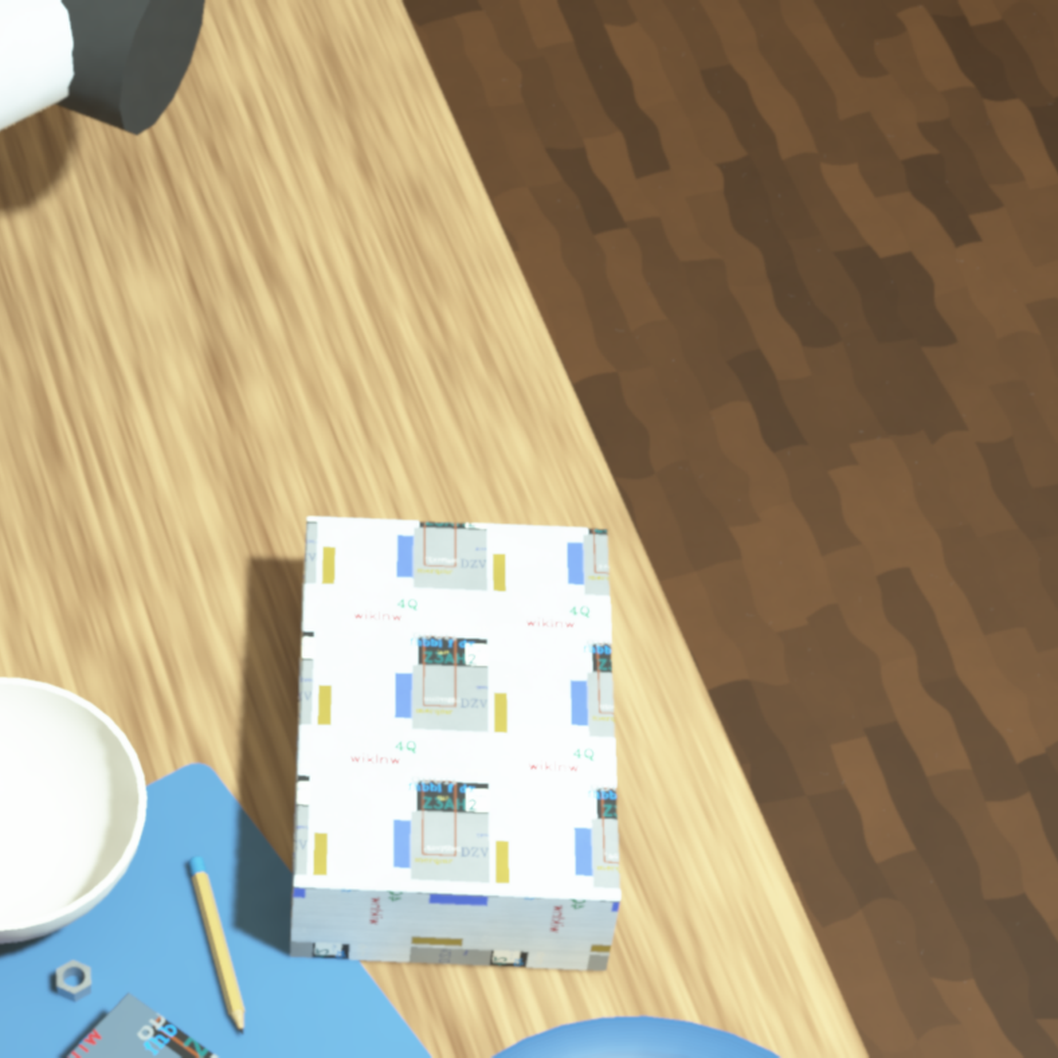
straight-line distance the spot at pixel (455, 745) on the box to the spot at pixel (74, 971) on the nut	0.21 m
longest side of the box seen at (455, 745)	0.23 m
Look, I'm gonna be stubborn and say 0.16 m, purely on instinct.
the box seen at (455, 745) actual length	0.23 m
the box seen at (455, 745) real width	0.15 m
